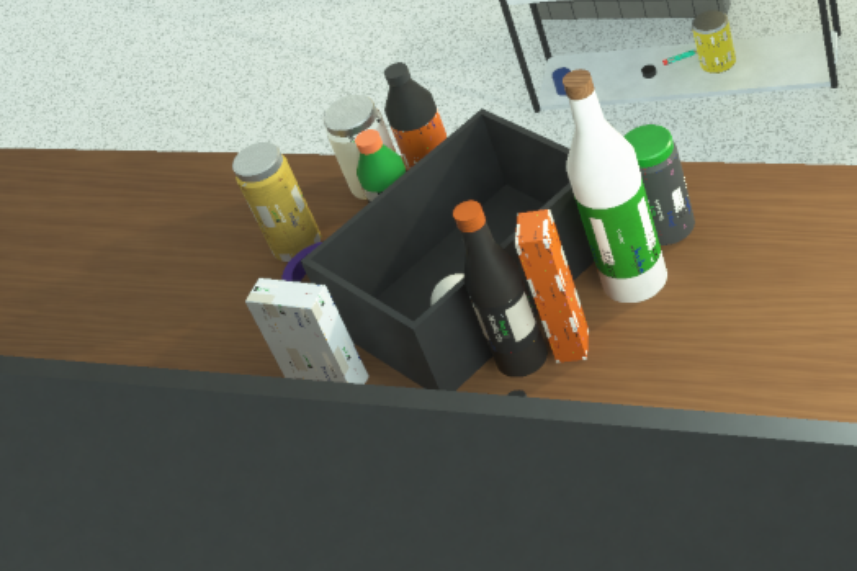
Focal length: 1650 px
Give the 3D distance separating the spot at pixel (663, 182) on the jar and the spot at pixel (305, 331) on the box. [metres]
0.43 metres
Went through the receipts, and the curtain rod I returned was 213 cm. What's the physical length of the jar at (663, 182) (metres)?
0.14 metres
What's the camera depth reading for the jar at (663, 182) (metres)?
1.85 metres
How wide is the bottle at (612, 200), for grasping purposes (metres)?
0.07 metres
